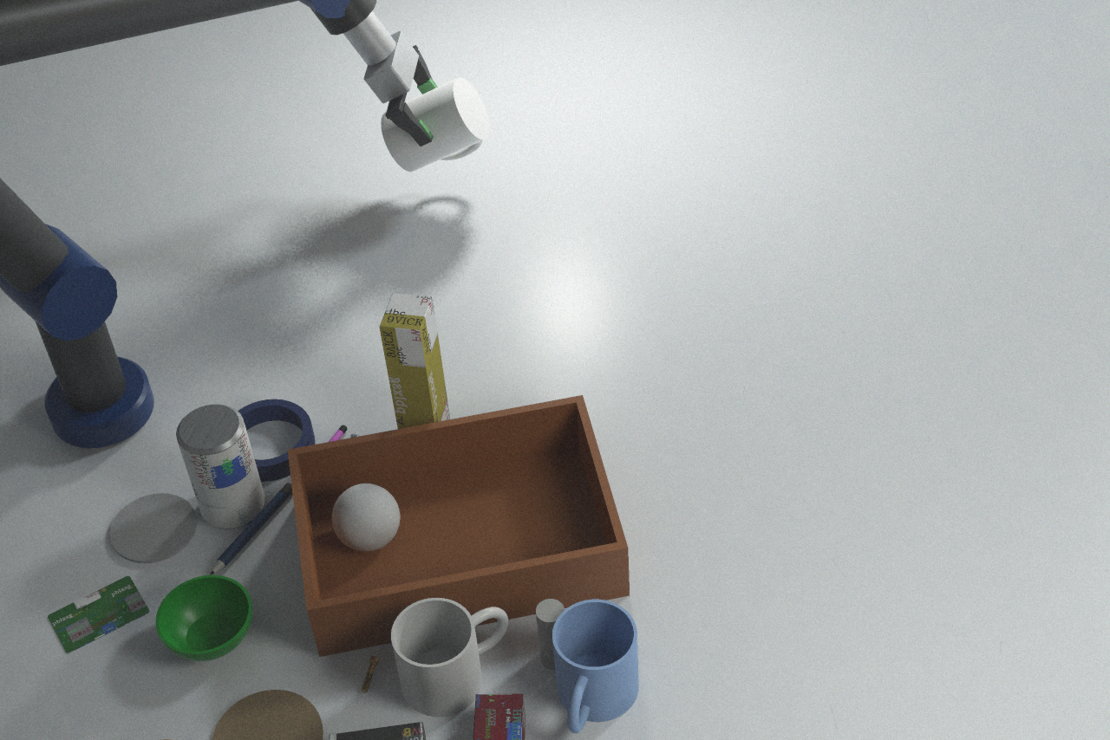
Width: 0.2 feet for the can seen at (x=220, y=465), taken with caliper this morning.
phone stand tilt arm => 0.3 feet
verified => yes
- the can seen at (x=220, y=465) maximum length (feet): 0.4
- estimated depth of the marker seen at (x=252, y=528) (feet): 5.2
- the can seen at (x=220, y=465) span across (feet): 0.2
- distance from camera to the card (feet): 5
